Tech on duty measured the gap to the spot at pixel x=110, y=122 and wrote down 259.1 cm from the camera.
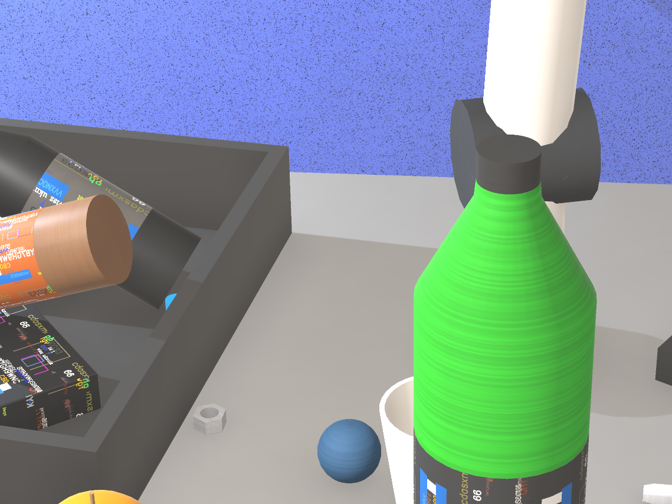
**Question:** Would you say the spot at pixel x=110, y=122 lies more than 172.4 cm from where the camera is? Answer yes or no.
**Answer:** yes

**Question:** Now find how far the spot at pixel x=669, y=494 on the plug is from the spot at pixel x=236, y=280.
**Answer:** 48.8 cm

